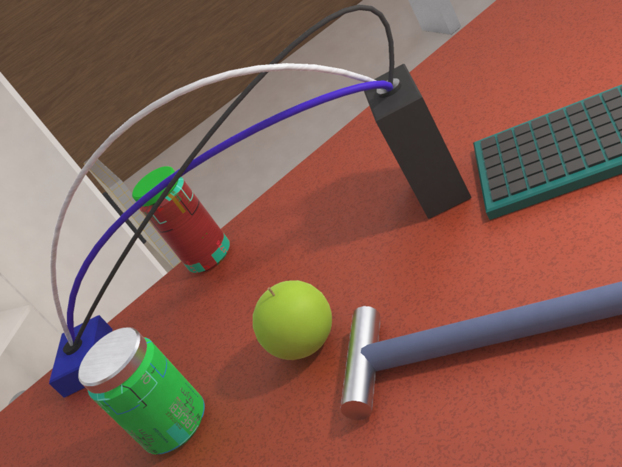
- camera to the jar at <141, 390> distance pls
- It's roughly 70.2 centimetres from the lens.
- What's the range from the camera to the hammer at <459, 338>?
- Roughly 64.5 centimetres.
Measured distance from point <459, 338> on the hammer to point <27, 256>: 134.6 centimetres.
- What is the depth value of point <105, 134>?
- The depth is 372 centimetres.
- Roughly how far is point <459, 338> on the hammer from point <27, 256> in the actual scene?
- Using the given value, 134.6 centimetres.
